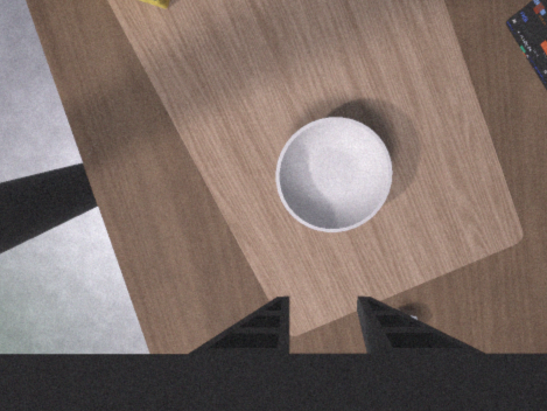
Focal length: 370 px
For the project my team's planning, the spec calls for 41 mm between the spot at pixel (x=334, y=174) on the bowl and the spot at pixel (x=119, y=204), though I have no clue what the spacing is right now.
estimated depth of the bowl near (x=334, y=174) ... 338 mm
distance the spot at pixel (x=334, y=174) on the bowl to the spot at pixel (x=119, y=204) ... 204 mm
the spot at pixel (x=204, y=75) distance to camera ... 327 mm
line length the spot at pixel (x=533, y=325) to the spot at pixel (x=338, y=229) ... 237 mm
